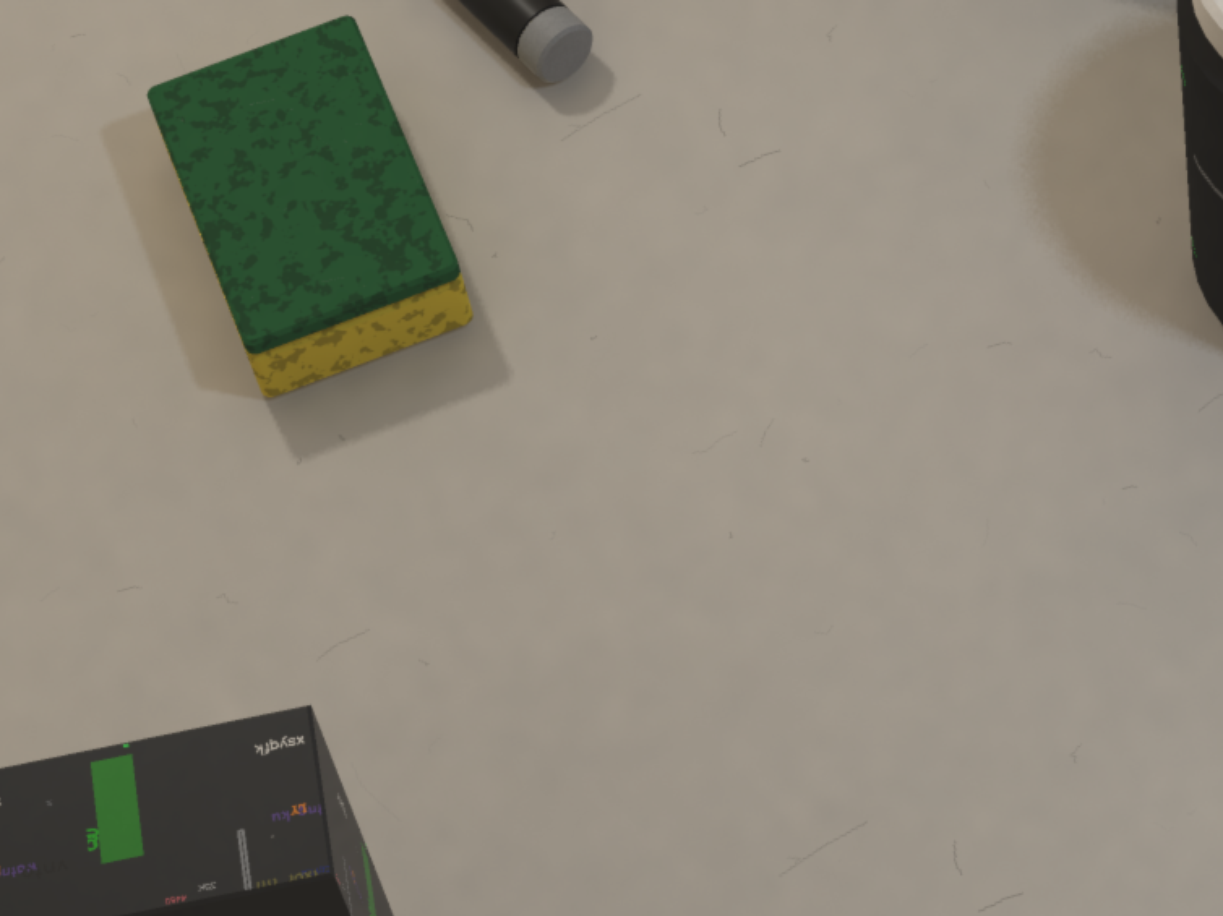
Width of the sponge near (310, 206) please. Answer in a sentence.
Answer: The sponge near (310, 206) has a width of 0.06 m.
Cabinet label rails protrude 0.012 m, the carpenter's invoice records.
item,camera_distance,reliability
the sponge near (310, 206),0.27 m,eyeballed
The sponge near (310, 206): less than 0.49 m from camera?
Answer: no
